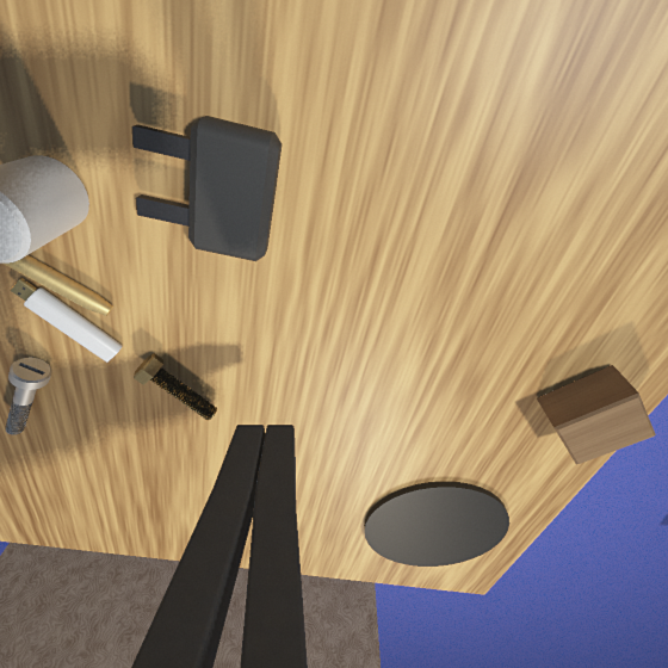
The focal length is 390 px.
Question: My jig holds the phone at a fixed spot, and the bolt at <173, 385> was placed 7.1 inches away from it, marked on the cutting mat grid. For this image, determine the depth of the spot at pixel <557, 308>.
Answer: roughly 6.5 inches

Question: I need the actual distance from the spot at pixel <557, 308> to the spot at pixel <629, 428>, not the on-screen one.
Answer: roughly 2.6 inches

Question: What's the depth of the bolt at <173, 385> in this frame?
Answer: 7.1 inches

